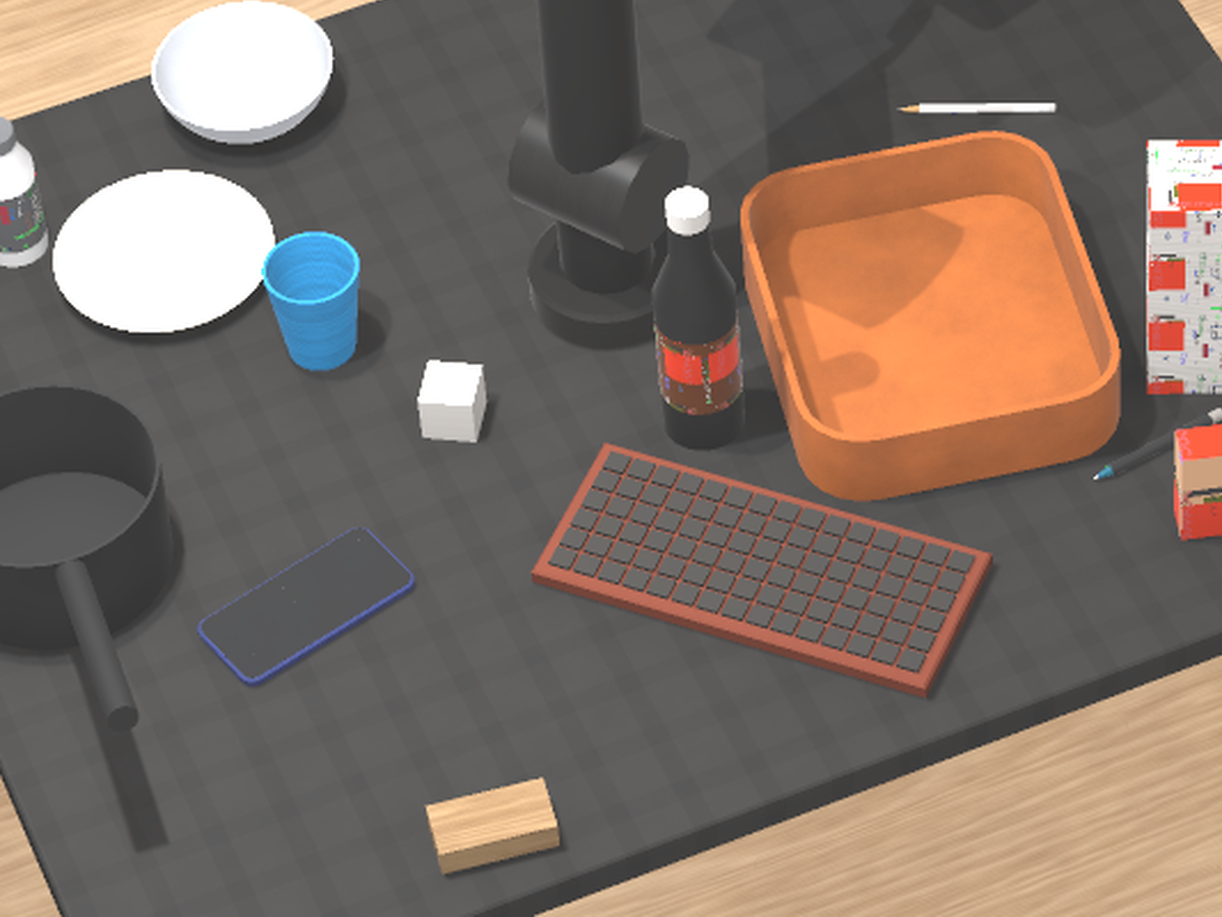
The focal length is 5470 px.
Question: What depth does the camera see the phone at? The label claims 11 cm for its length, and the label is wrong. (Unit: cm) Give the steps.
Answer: Actual size ~ 14.5 cm
Edges: (221, 658), (390, 553)
Apparent size = sqrt((390 - 221)**2 + (658 - 553)**2) = 199 px
Depth = focal length * actual size / apparent size = 5470 * 14.5 / 199 = 398.6 cm
